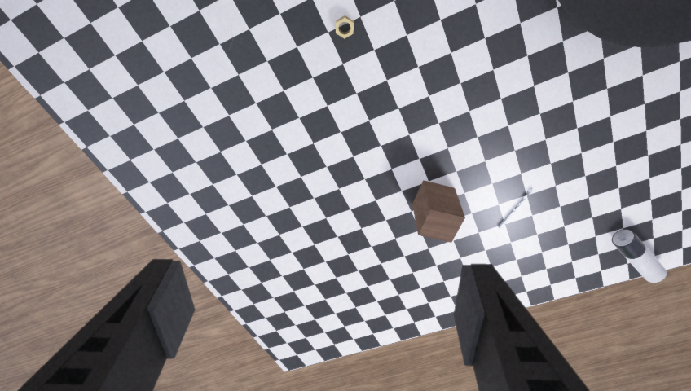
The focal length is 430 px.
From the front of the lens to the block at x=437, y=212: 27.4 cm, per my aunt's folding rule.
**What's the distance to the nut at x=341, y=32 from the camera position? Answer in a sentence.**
In camera coordinates, the nut at x=341, y=32 has a depth of 24.1 cm.

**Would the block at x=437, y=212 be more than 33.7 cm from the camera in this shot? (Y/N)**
N

